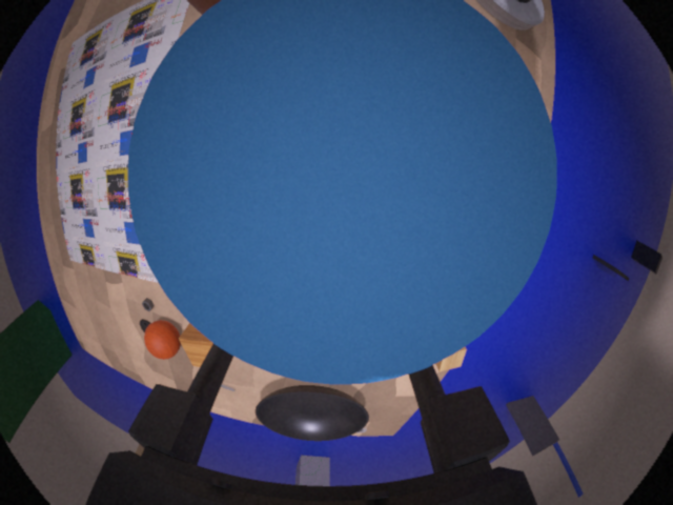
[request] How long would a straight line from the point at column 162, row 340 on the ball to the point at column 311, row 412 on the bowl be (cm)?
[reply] It's about 20.9 cm.
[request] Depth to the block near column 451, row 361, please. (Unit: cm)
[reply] Looks like 21.8 cm.
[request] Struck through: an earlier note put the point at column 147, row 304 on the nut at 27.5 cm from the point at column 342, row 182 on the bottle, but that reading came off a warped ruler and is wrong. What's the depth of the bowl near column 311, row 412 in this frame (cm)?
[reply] Close to 26.7 cm.
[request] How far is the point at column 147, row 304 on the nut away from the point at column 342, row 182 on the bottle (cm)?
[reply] About 27.7 cm apart.
